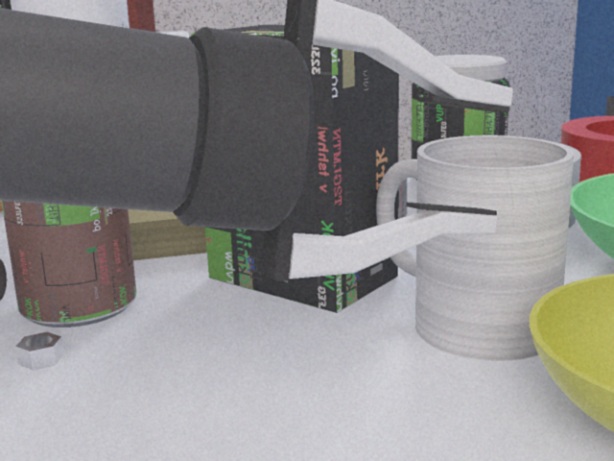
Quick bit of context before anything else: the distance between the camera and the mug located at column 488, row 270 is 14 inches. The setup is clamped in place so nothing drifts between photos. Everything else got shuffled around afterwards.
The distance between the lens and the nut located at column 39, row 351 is 14.7 inches.
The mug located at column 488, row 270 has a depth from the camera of 14 inches.
